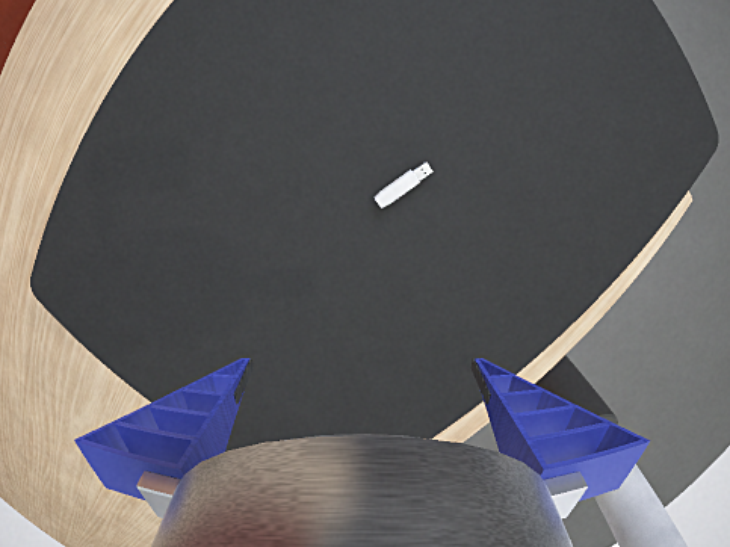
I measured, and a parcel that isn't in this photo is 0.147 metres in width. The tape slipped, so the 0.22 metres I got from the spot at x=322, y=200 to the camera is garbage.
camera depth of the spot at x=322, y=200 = 0.25 metres
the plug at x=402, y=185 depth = 0.237 metres
